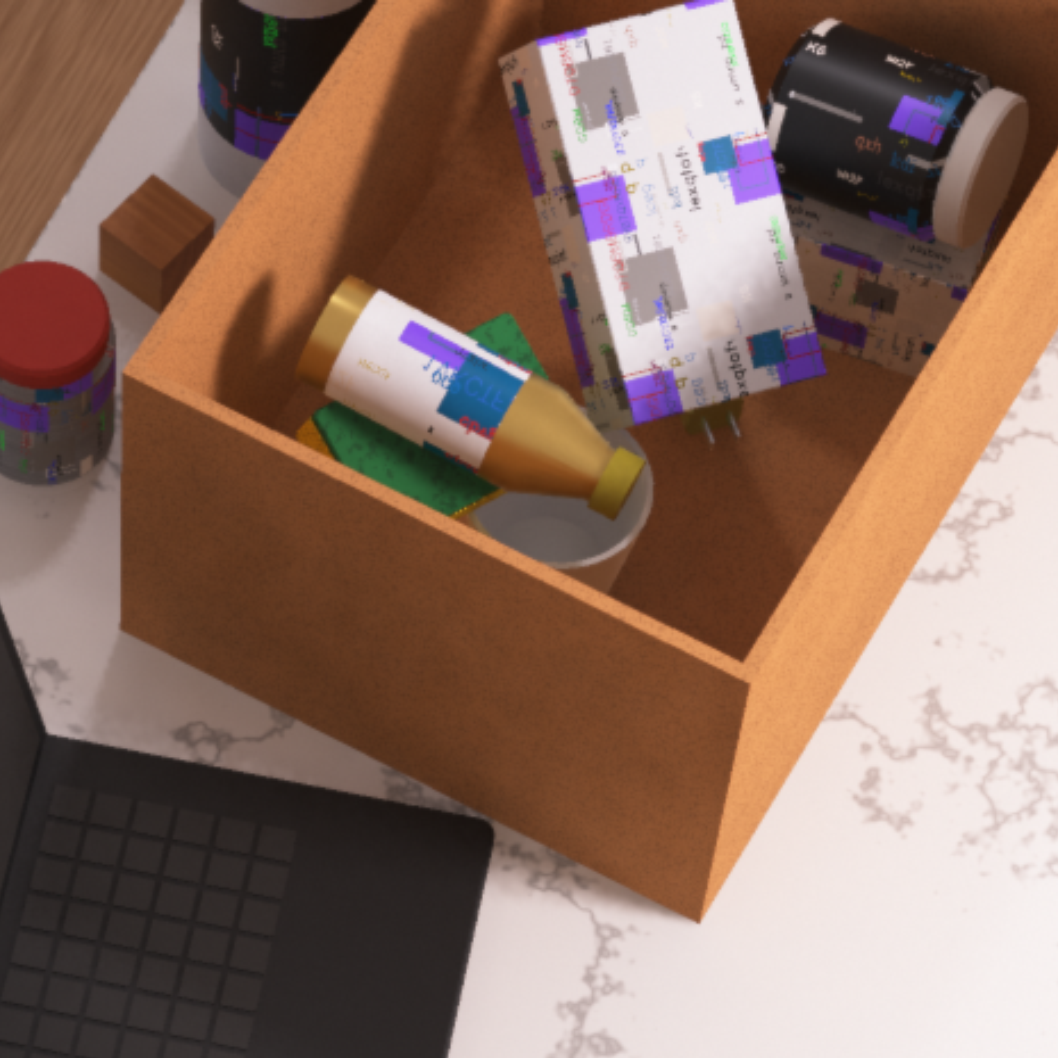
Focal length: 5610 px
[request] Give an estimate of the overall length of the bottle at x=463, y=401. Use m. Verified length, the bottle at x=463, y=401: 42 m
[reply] It looks closer to 0.15 m, so I'd double-check that 42 m.
